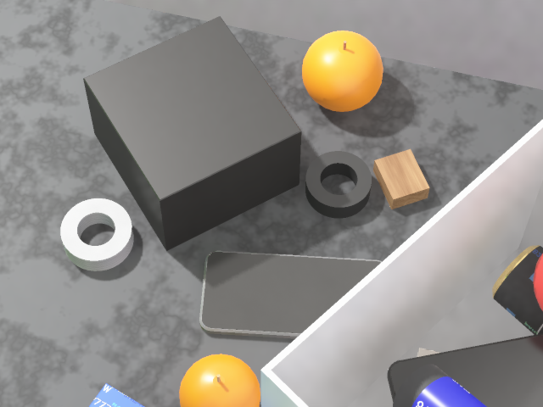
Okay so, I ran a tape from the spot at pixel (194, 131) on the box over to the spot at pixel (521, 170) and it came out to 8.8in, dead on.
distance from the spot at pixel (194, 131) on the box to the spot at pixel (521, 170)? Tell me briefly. The answer is 8.8in.
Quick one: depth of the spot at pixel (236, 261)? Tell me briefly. That's 35.6in.
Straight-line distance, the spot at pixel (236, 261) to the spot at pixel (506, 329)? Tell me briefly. I get 7.4in.
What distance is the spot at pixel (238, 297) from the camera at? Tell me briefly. 35in.
